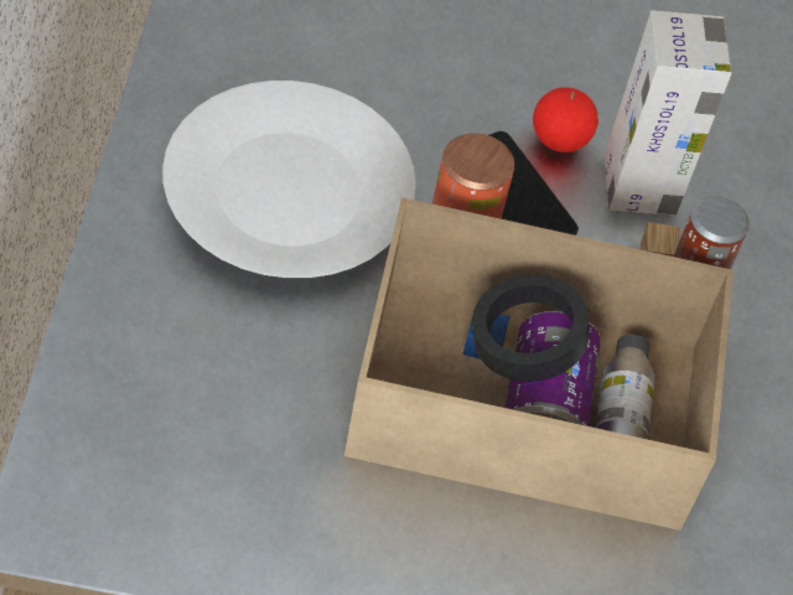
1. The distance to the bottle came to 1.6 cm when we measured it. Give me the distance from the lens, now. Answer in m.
Roughly 1.64m. The 1.6 cm figure must have the wrong number or unit.
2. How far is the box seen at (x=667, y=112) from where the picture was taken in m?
1.71m
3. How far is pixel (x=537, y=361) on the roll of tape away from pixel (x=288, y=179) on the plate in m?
0.35m
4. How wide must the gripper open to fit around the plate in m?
0.24m
